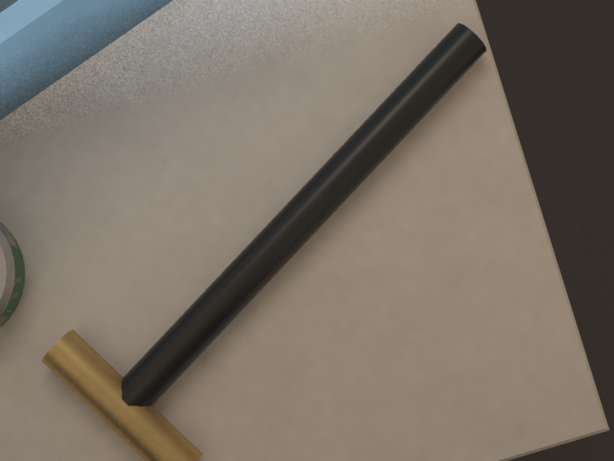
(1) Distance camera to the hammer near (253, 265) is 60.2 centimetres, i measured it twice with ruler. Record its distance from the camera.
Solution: 60.2 centimetres.
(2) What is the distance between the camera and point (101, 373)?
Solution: 60 centimetres.
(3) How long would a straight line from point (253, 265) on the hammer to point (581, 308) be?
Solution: 58.7 centimetres.
